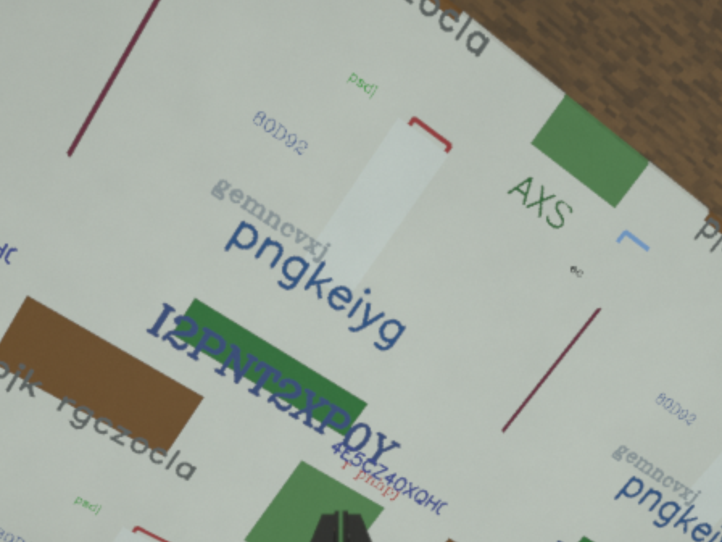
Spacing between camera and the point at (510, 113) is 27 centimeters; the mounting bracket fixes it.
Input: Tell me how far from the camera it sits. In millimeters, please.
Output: 270
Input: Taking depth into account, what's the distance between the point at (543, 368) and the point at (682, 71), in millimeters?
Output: 1236
